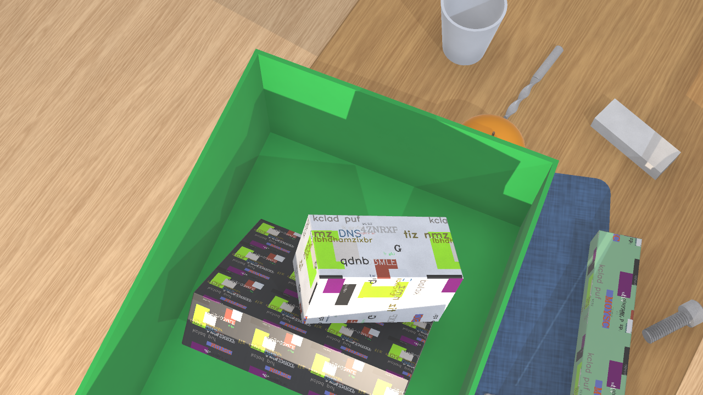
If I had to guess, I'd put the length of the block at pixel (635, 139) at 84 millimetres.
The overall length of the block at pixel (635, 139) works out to 92 millimetres.
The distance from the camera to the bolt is 949 millimetres.
